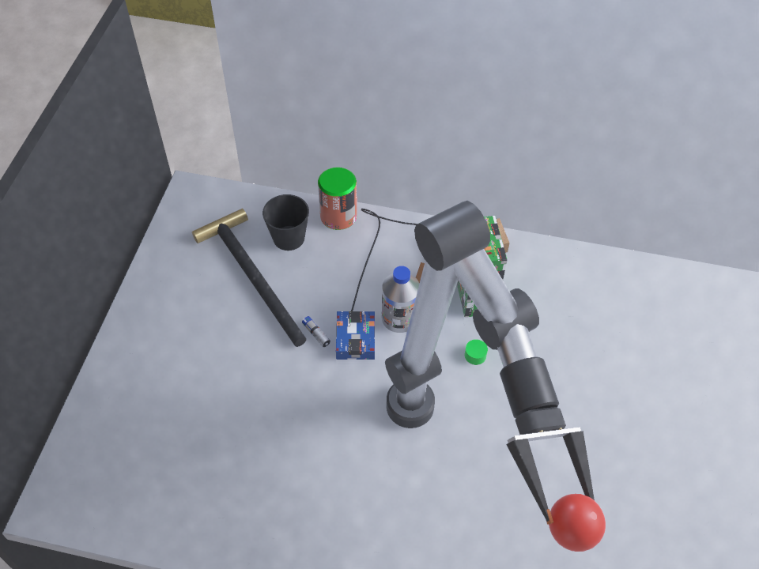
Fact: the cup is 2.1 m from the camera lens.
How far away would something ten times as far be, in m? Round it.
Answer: 21 m
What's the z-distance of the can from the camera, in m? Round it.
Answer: 2 m
